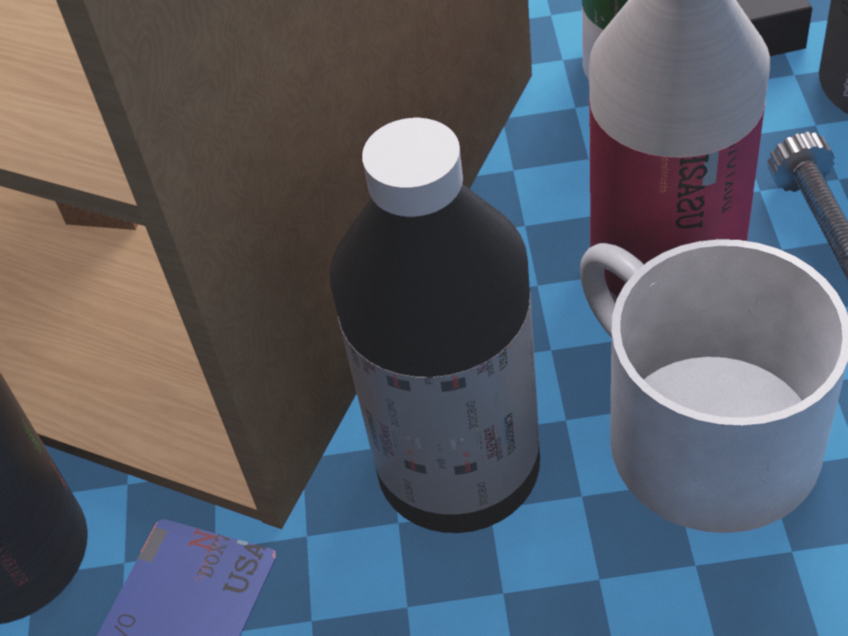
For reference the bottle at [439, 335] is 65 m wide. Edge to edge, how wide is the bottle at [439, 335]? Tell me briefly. 65 m can't be right. It looks like about 65 mm.
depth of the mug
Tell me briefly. 559 mm from the camera.
